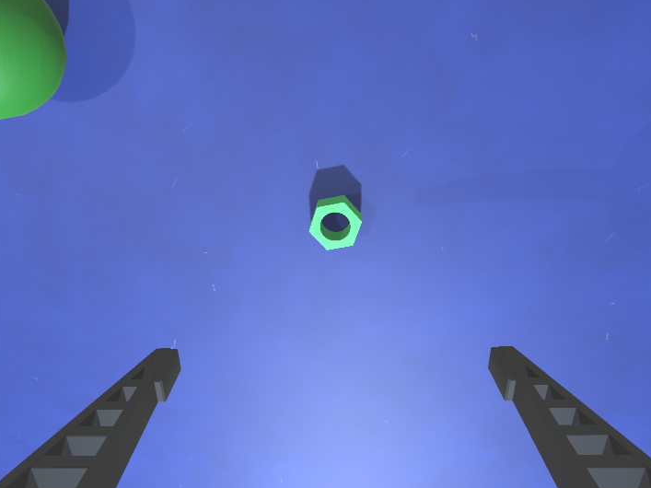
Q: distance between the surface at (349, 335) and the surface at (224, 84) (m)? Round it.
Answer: 0.17
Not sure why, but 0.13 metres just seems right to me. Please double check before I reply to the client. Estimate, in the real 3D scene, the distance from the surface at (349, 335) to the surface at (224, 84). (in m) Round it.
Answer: 0.17
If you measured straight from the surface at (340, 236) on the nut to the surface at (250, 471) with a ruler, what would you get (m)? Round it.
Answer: 0.21
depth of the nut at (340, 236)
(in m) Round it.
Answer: 0.25
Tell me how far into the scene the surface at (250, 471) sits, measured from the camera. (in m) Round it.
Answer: 0.34
